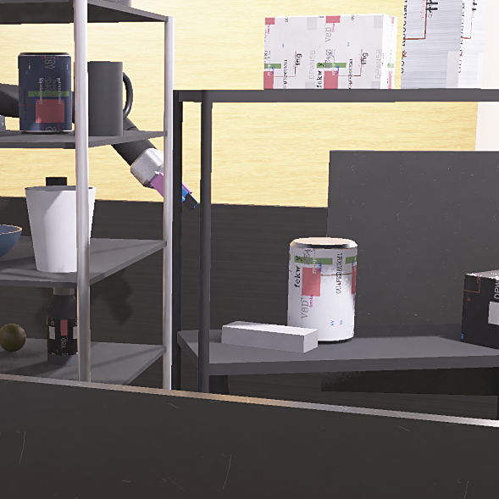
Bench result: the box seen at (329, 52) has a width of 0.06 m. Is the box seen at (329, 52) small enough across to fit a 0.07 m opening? Yes
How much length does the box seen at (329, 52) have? 0.11 m
